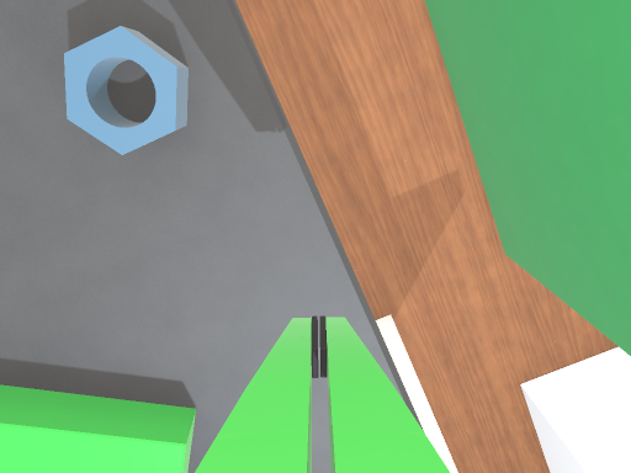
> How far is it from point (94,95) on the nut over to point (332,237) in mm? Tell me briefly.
The 3D distance between point (94,95) on the nut and point (332,237) comes to 110mm.
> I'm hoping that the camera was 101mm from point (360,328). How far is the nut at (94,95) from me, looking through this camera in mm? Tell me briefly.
The camera sees the nut at (94,95) at a depth of 175mm.
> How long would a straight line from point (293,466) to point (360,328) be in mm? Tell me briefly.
The vector from point (293,466) to point (360,328) has a length of 159mm.
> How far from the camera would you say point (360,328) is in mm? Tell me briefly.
Seen from the camera, point (360,328) lies at a depth of 227mm.
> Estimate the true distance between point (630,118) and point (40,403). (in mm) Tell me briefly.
The straight-line distance between point (630,118) and point (40,403) is 605mm.
